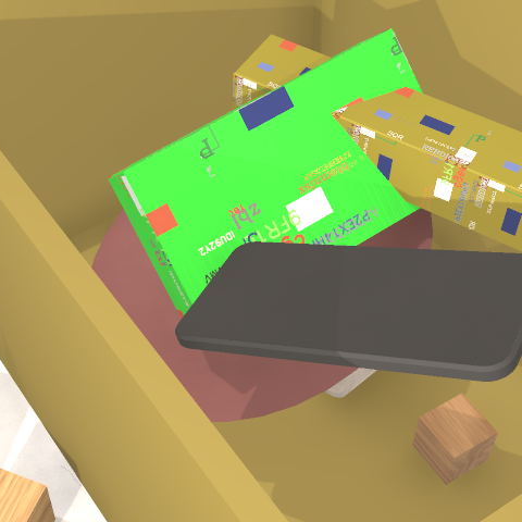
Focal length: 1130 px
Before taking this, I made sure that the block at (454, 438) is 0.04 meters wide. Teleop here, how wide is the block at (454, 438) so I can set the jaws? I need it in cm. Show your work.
Physical span ~ 4.0 cm (as stated)
Answer: 4.0 cm
